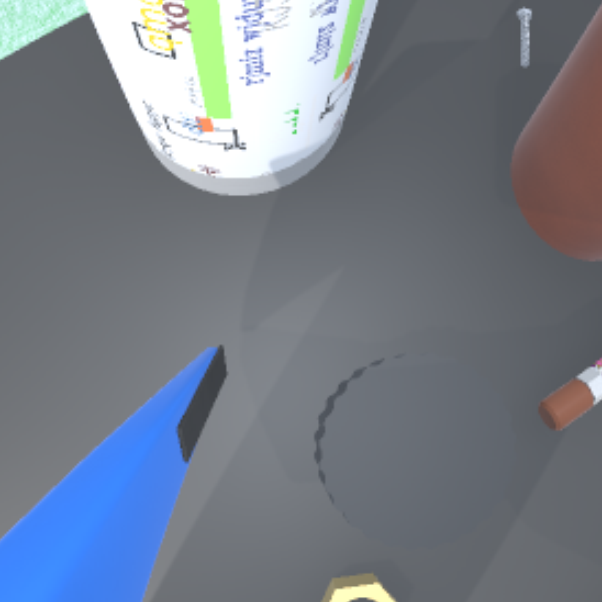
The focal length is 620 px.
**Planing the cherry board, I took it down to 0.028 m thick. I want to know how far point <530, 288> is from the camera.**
0.173 m.

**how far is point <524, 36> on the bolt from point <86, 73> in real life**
0.142 m.

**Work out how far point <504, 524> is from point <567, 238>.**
0.084 m.

